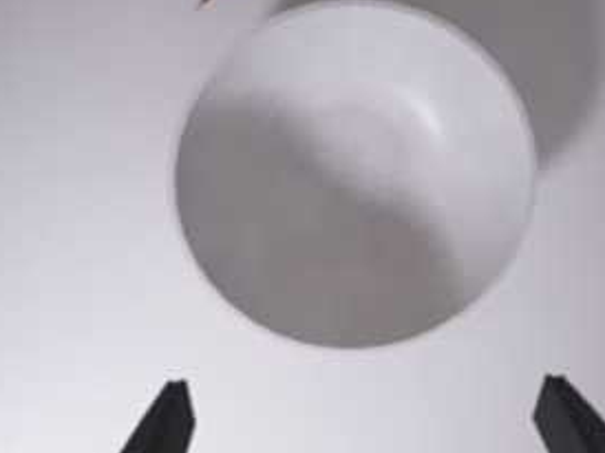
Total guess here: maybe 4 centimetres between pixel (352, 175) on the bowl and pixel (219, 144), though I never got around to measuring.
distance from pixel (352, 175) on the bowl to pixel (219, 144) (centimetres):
7
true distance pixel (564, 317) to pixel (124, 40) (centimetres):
30
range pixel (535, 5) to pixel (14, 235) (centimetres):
32
